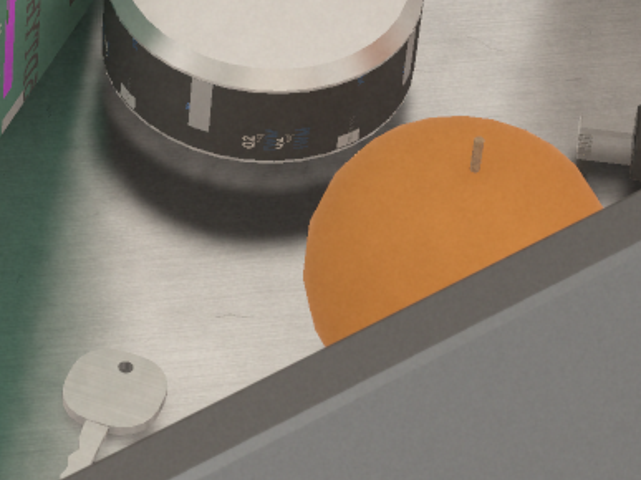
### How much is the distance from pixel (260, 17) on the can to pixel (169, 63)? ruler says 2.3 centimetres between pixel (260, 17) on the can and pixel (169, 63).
2.3 centimetres.

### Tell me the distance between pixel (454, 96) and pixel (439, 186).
10.3 centimetres.

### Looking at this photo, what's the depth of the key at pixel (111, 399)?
90.2 centimetres.

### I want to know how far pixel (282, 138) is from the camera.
94.6 centimetres.

